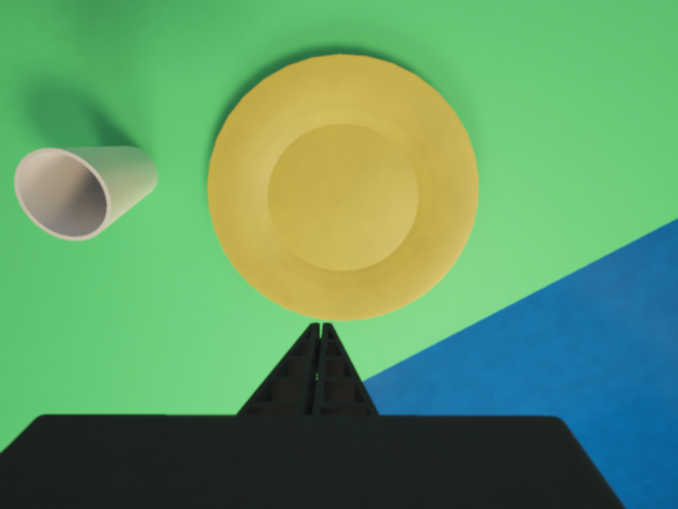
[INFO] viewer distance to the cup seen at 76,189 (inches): 13
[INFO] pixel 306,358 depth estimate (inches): 4.8
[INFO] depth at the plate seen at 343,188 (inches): 14.6
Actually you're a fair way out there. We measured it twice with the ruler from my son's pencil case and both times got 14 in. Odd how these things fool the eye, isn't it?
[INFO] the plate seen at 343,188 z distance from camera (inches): 14
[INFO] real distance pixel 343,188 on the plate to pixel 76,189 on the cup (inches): 8.9
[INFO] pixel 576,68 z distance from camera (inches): 12.5
